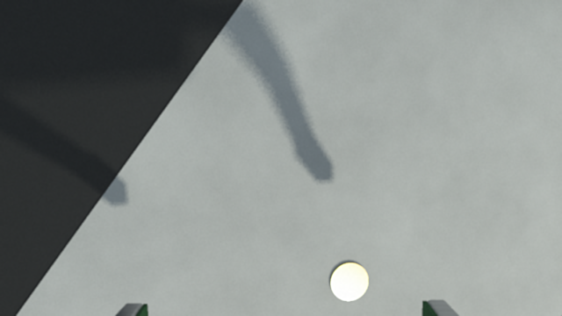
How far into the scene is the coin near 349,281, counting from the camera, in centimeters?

19.1 centimetres

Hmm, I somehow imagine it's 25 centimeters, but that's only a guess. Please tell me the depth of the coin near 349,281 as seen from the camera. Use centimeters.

19.1 centimetres

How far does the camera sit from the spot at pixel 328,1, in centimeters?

18.2 centimetres

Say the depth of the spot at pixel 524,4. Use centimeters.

19.6 centimetres

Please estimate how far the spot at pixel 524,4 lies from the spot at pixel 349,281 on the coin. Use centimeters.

19.1 centimetres

